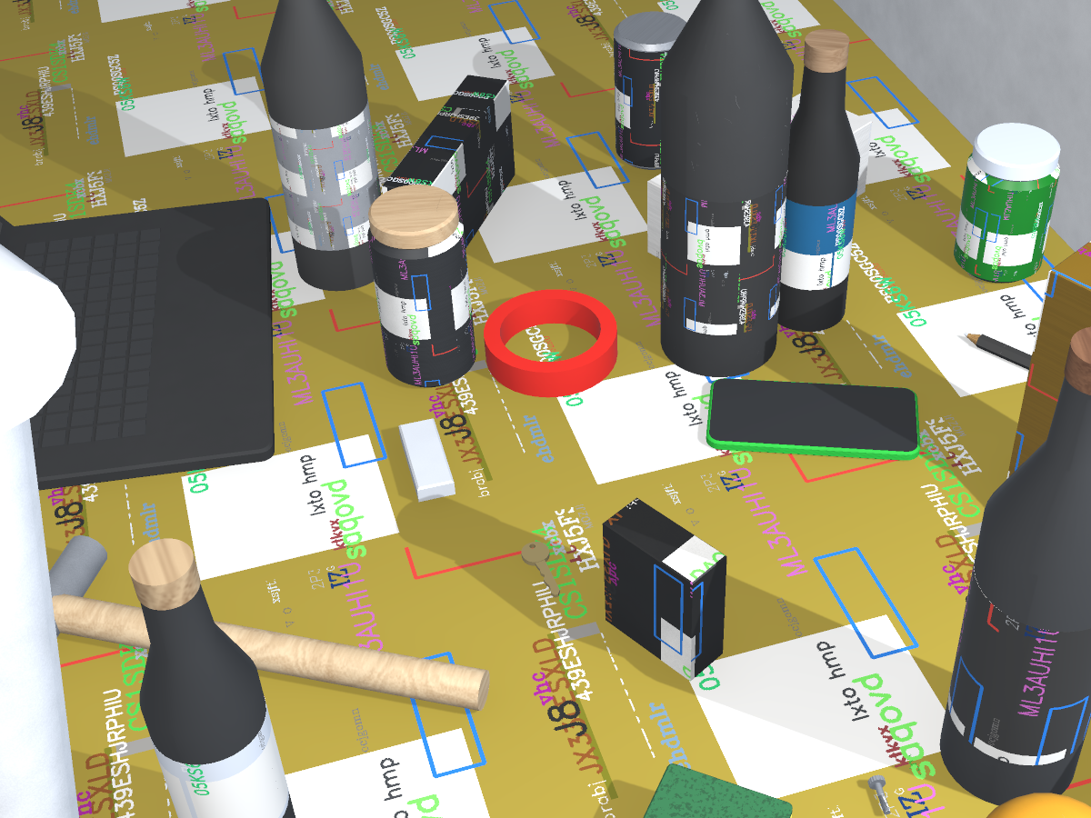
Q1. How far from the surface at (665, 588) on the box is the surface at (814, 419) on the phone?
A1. 24.8 cm

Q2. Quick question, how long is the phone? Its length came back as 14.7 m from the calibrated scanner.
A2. That 14.7 m doesn't fit this picture. I'd estimate 14.7 cm.

